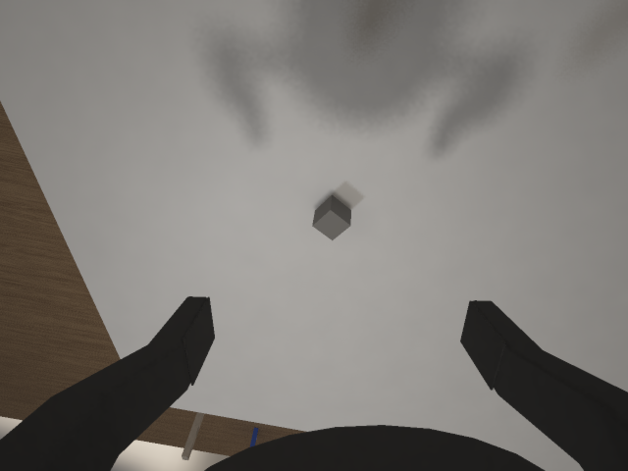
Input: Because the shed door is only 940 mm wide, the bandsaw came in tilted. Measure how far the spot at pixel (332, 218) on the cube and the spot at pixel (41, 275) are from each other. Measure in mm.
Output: 2289 mm
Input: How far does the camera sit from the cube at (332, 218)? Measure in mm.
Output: 227 mm
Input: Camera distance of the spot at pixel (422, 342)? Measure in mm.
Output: 351 mm
